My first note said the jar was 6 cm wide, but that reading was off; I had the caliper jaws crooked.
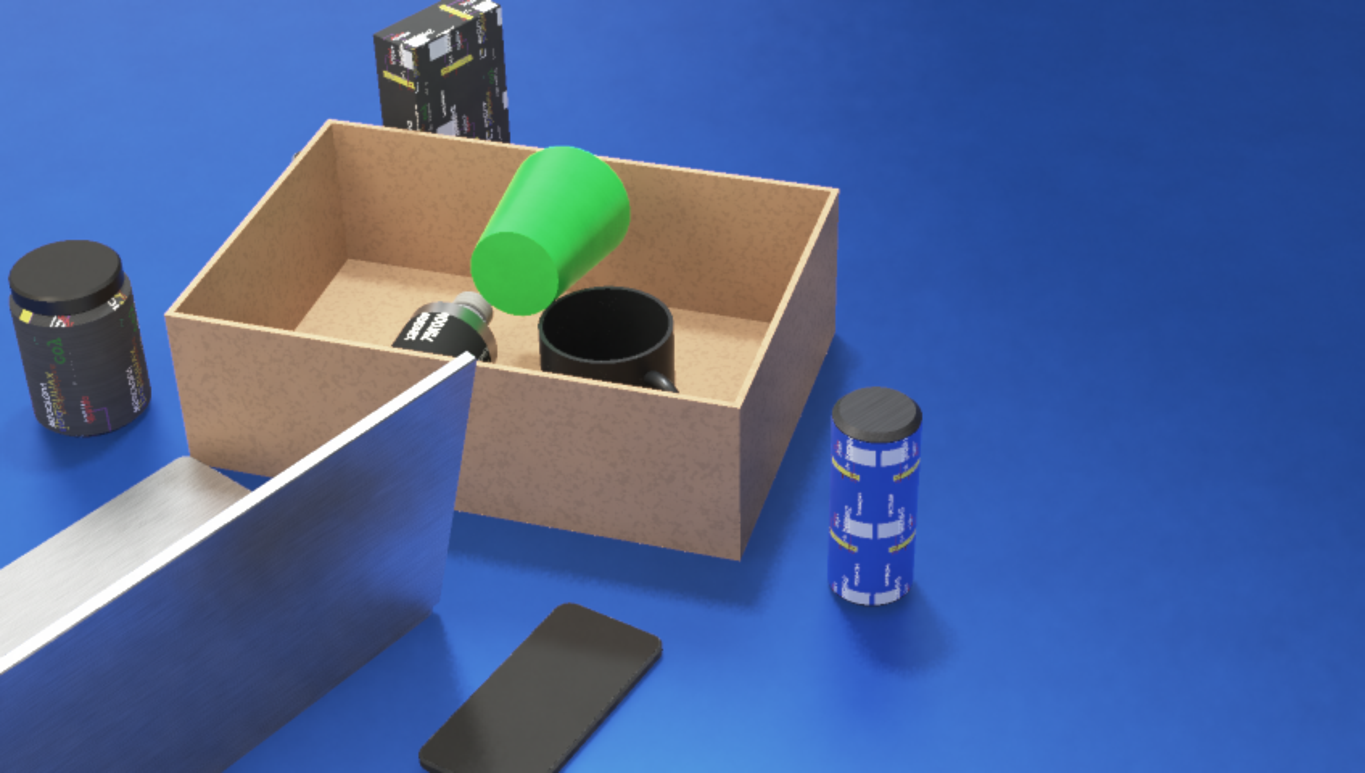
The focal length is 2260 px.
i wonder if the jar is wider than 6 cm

yes

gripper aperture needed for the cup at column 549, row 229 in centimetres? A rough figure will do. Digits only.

8

